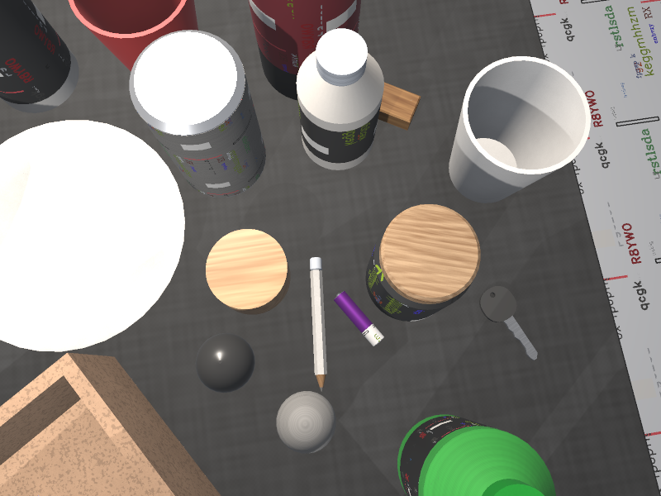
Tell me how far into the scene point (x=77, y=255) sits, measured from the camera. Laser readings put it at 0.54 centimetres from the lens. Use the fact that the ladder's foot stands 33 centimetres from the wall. About 41.6 centimetres, going by the photo. Is 0.54 centimetres a typo?
